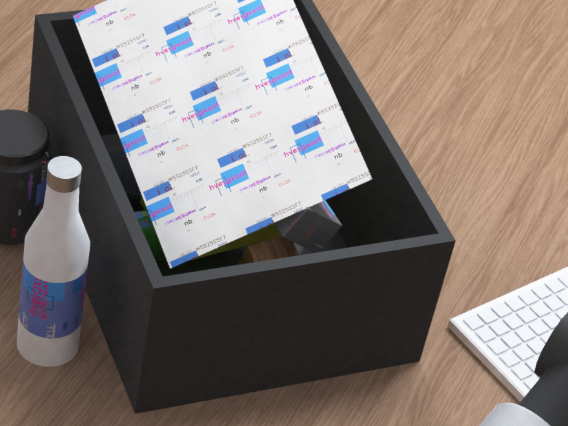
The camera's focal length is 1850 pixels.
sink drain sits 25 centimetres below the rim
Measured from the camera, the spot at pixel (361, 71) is 219 centimetres away.
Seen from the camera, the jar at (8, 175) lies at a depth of 182 centimetres.
